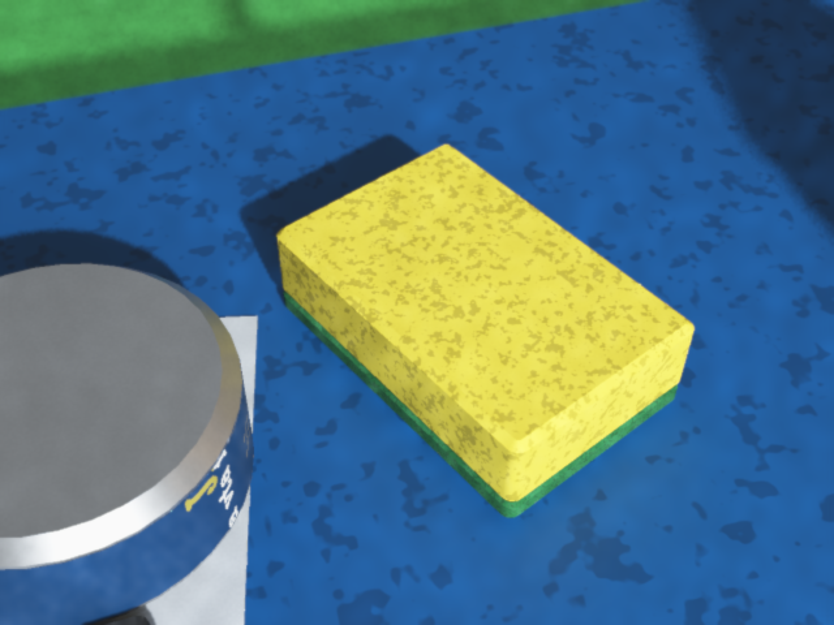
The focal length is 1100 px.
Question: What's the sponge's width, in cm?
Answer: 6.5

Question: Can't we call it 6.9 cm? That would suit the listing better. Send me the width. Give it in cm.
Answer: 6.5

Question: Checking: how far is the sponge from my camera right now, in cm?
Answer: 26.5

